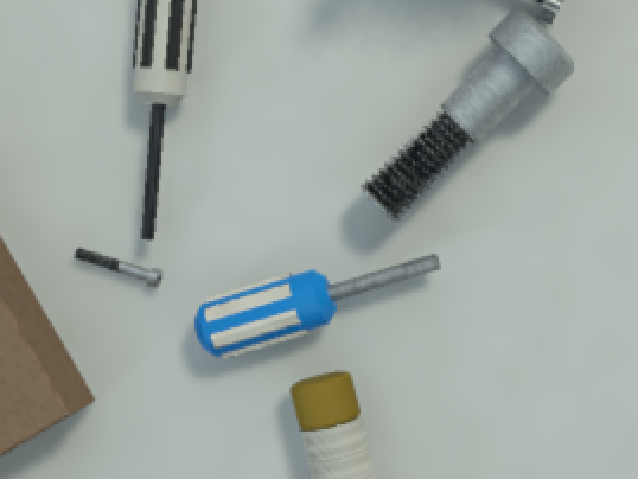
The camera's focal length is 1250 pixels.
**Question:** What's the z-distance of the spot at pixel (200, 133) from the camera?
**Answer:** Approx. 387 mm.

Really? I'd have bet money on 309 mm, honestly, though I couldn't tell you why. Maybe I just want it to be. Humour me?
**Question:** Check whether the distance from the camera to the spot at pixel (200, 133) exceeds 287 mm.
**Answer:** Yes.

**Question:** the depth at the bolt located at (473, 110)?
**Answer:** Approx. 355 mm.

